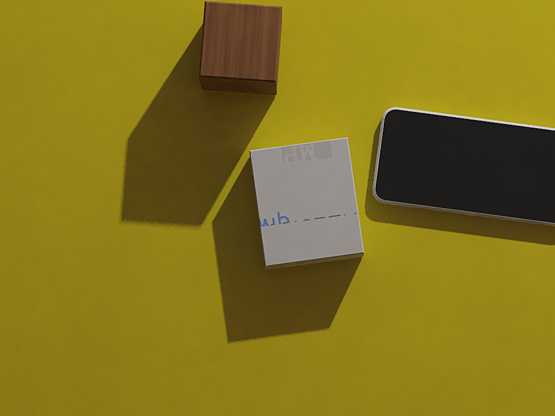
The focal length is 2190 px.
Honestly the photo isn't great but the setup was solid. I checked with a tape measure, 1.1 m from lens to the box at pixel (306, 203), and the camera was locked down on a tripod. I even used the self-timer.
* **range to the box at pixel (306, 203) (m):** 1.1
